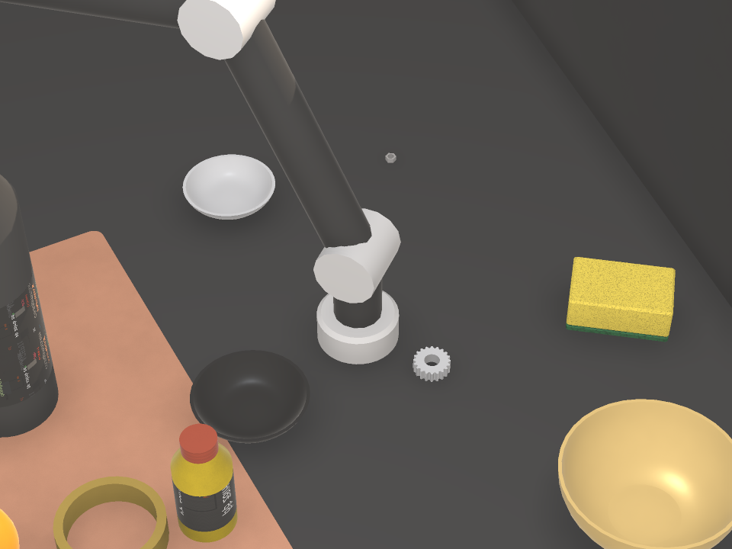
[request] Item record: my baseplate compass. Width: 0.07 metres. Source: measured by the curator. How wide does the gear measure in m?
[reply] 0.03 metres
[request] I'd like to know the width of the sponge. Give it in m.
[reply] 0.09 metres
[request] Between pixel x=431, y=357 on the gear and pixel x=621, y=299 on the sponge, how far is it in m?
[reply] 0.18 metres
